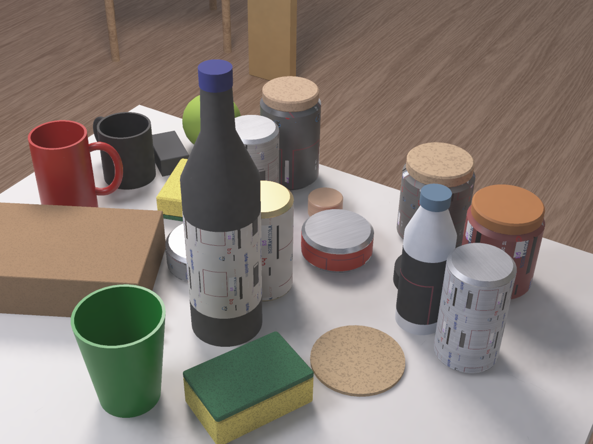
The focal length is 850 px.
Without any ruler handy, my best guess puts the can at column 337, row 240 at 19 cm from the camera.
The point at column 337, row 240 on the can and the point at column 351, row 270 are 3.8 cm apart.
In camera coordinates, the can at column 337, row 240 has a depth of 97.9 cm.
